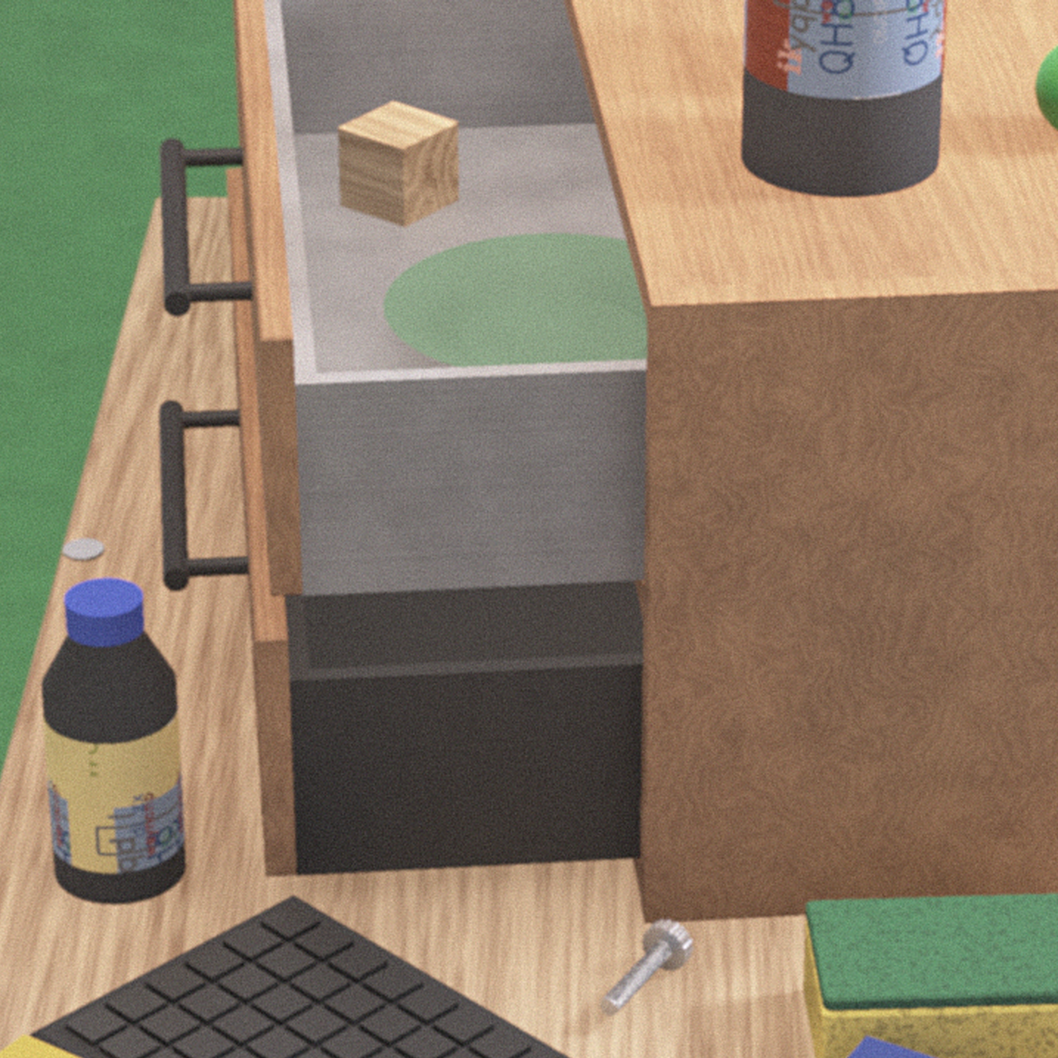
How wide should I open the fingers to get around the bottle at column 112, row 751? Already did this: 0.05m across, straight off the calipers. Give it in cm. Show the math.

True size ≈ 5.0 cm, as given
No estimate is needed, so the answer is 5.0 cm.
